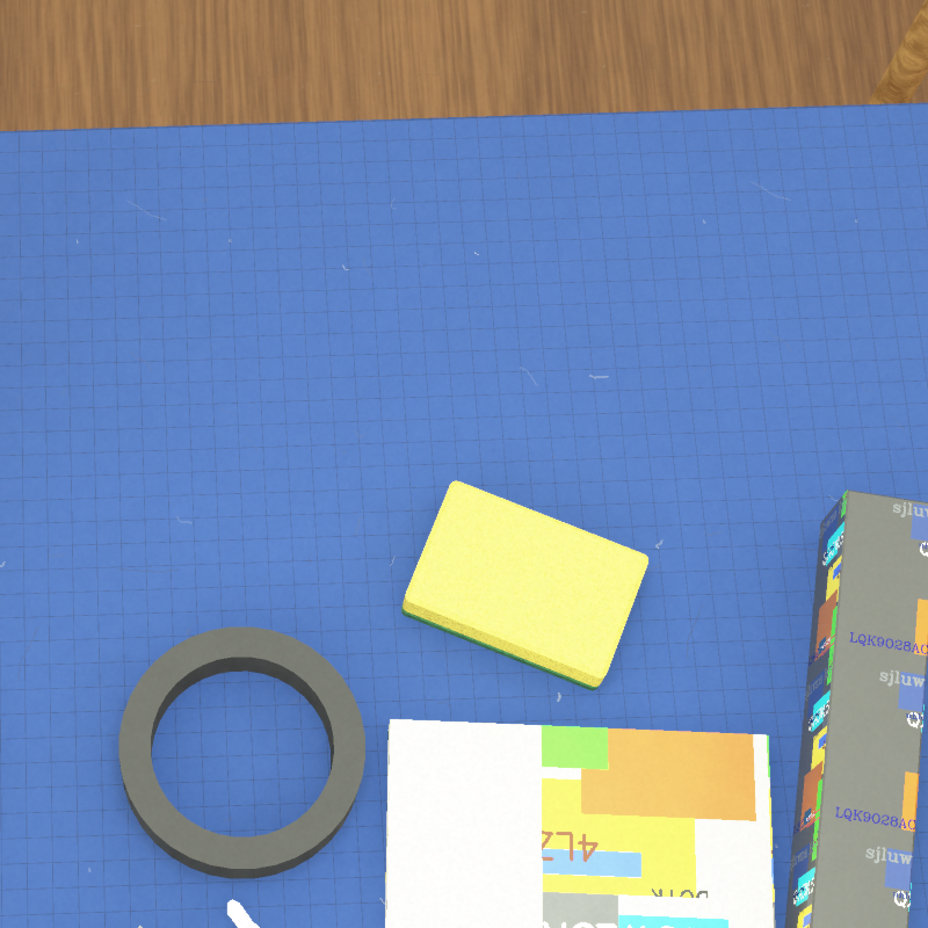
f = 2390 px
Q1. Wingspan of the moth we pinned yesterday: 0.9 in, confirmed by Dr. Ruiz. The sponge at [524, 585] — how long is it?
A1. 3.5 in

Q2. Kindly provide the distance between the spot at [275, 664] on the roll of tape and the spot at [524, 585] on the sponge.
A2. 4.4 in

